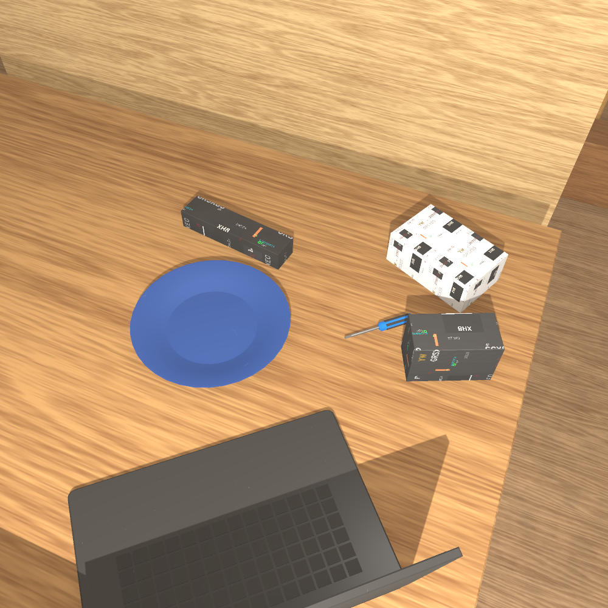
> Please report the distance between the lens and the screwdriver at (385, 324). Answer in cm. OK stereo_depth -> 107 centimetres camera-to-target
107 centimetres.
